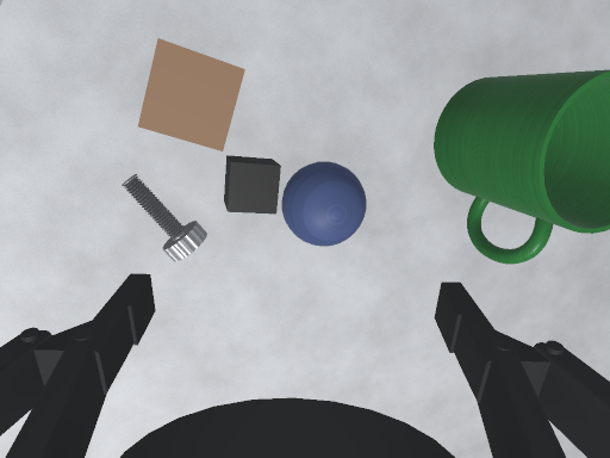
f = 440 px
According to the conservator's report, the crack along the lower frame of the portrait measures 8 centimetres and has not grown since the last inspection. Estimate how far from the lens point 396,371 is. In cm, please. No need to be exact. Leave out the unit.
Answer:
39
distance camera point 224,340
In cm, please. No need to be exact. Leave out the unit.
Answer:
34
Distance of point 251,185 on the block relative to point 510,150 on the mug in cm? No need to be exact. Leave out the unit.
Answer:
15
